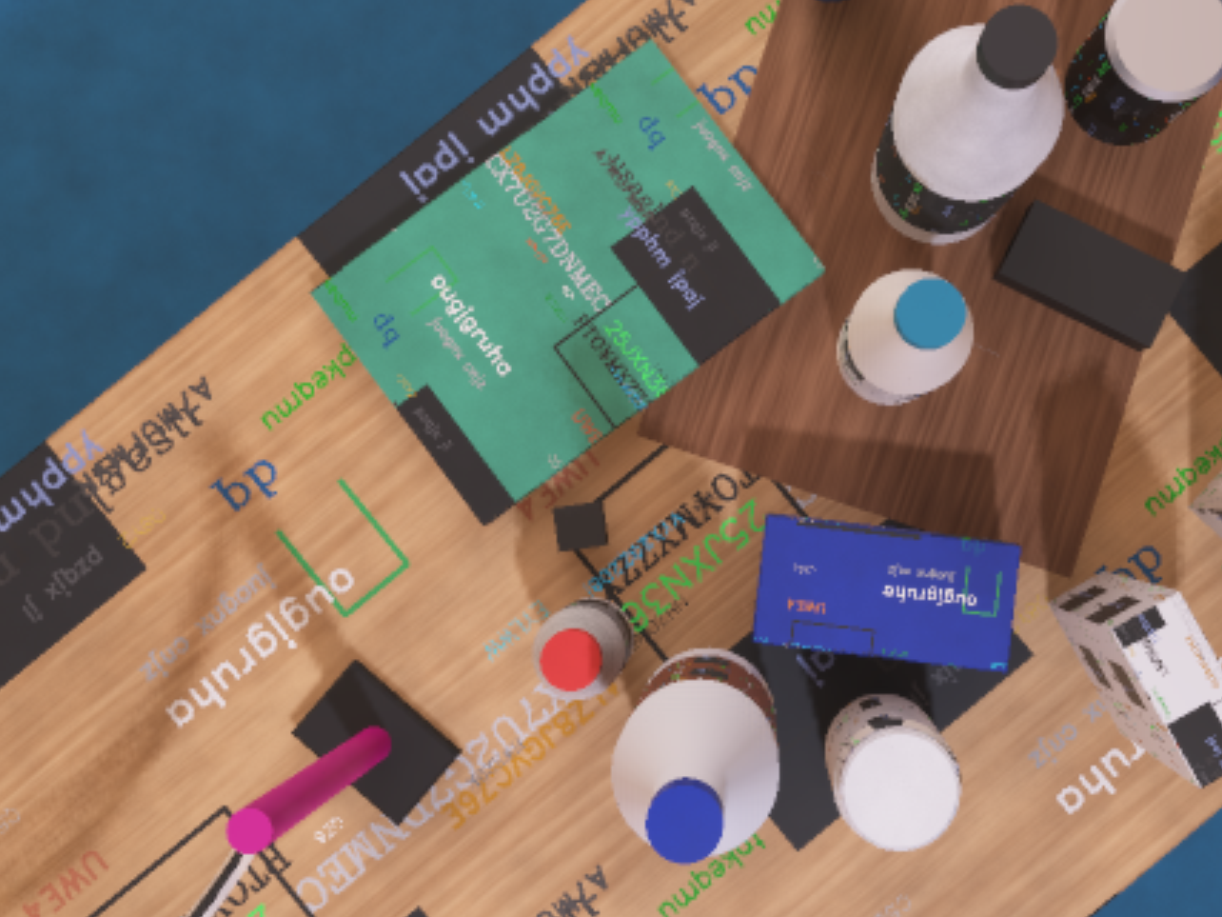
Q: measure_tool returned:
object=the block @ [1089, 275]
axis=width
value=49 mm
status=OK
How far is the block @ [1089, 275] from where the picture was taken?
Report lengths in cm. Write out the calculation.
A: Actual size = 4.9 cm (given)
Edges: (1070, 314), (1110, 235)
Size in pixels = √((1110 − 1070)² + (314 − 235)²) = 89 px
Focal length ≈ 1710 px
Depth = focal length × actual size ÷ size in pixels = 1710 × 4.9 ÷ 89 = 94.1 cm
